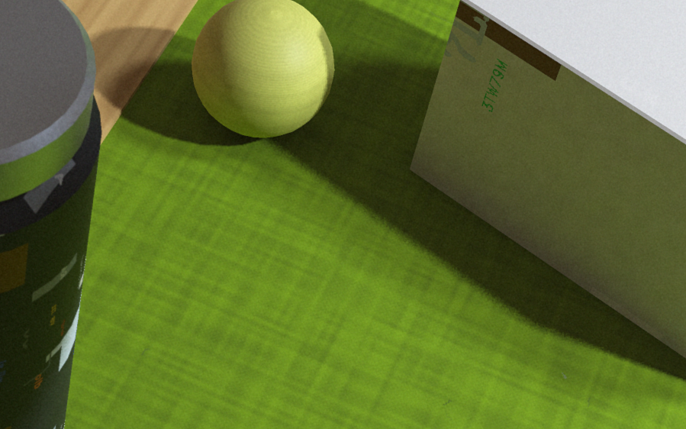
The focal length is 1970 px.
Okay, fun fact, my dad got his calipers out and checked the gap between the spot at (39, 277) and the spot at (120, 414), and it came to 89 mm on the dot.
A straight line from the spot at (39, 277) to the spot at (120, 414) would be 89 mm long.
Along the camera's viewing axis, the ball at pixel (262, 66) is 451 mm out.
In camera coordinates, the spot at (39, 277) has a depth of 329 mm.
